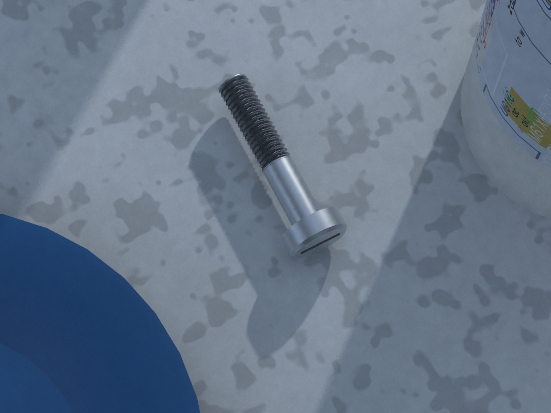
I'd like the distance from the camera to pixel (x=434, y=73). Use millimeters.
The camera is 445 millimeters from pixel (x=434, y=73).
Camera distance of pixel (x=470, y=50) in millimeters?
It's 447 millimeters away.
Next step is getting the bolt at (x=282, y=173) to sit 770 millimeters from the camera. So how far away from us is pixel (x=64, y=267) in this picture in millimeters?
Roughly 413 millimeters.
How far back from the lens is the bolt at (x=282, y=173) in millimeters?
It's about 420 millimeters away.
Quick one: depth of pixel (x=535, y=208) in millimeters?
Estimated at 427 millimeters.
